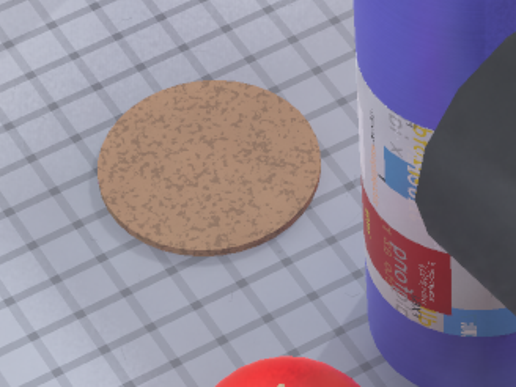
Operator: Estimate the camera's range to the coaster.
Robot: Its depth is about 1.42m.
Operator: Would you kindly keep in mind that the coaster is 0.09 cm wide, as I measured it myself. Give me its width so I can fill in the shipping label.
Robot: It looks closer to 0.09m, so I'd double-check that 0.09 cm.
